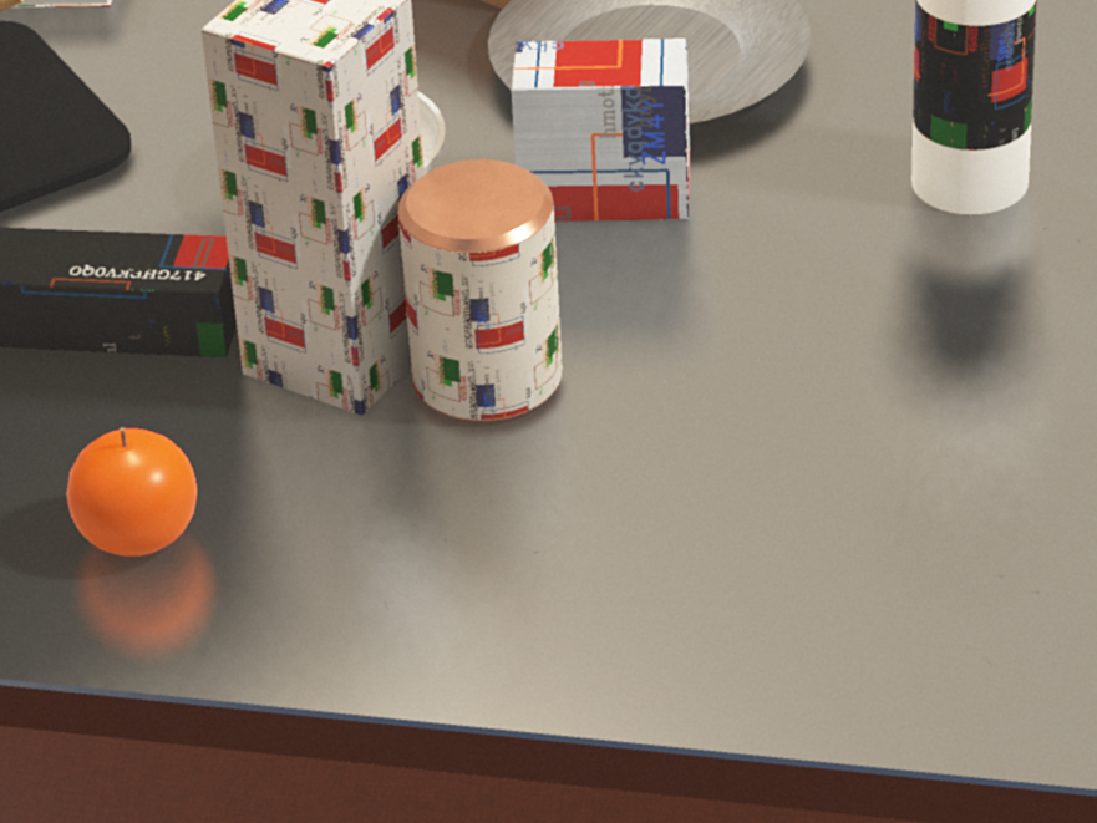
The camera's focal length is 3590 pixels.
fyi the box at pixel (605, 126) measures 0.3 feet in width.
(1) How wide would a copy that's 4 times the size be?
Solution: 1.2 feet
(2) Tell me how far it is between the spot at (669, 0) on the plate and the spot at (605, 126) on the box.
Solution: 0.7 feet
